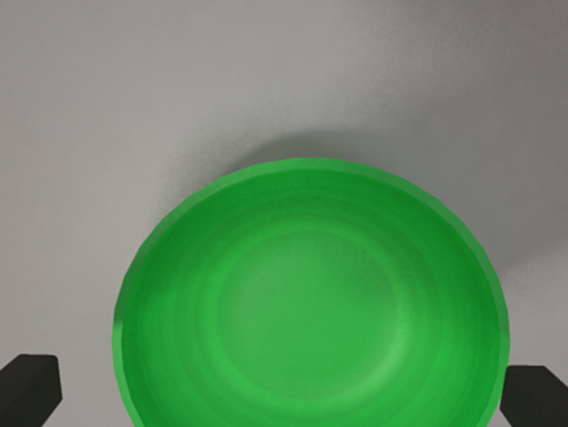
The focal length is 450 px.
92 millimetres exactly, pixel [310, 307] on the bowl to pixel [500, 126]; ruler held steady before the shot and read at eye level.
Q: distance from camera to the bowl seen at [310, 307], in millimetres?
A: 164
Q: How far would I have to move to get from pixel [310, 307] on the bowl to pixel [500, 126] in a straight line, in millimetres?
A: 92
